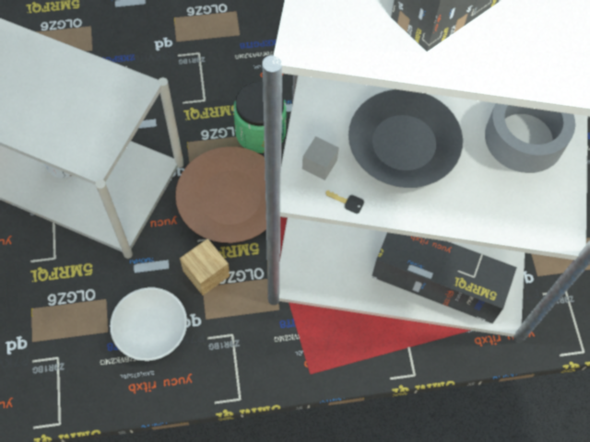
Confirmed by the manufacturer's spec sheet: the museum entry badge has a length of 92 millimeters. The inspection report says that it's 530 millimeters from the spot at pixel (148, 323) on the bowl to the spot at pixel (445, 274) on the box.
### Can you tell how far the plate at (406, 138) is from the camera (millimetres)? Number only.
1290

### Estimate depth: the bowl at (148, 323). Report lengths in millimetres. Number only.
1548

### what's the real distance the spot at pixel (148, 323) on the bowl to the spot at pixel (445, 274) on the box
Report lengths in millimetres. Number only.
530

